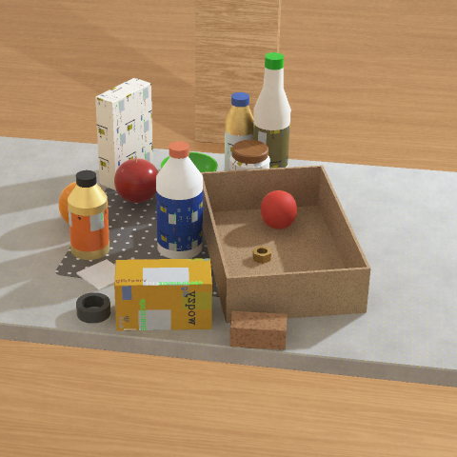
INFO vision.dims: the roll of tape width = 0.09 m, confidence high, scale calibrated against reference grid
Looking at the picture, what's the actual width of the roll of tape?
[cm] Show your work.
Physical size = 9.0 cm (as stated)
No estimate is needed, so the answer is 9.0 cm.
